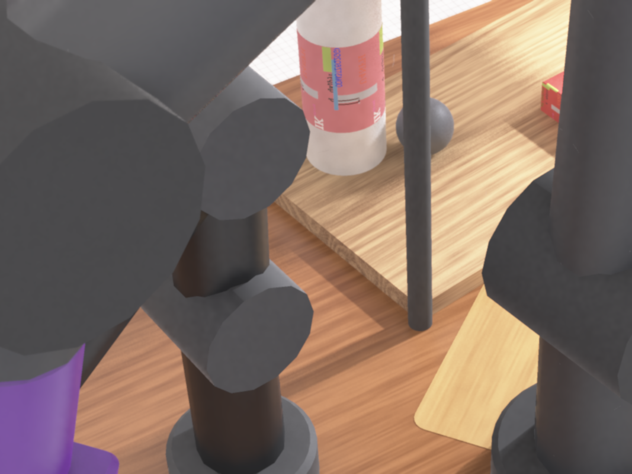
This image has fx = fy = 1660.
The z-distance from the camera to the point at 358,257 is 114.8 cm.
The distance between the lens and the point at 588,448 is 93.8 cm.
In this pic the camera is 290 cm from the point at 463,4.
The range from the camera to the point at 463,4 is 290 cm.
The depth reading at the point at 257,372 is 92.2 cm.
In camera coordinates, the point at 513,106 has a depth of 126.9 cm.
